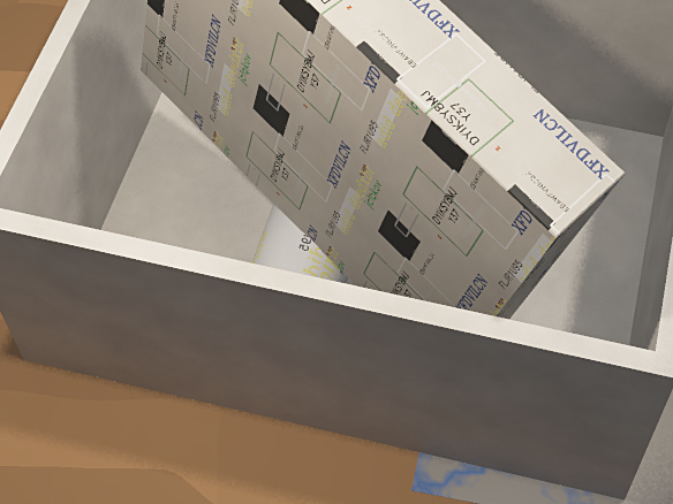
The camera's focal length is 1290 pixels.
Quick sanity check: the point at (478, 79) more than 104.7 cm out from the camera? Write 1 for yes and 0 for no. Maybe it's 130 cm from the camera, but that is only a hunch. 0
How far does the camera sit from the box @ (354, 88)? 68.2 cm
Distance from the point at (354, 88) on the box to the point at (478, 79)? 6.7 cm
